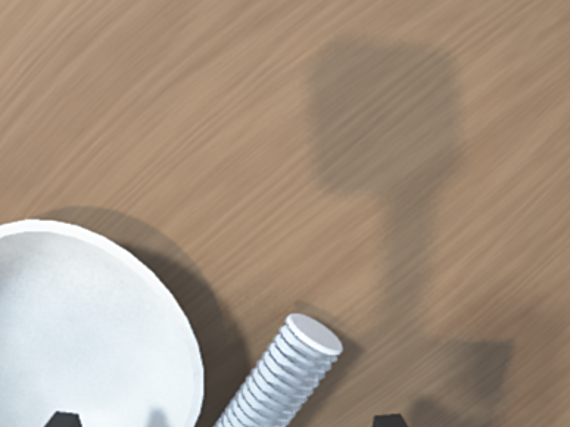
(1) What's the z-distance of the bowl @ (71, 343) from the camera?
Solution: Maybe 0.127 m.
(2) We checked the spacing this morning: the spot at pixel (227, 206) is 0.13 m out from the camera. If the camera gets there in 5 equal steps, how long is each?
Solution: It works out to 0.026 m.
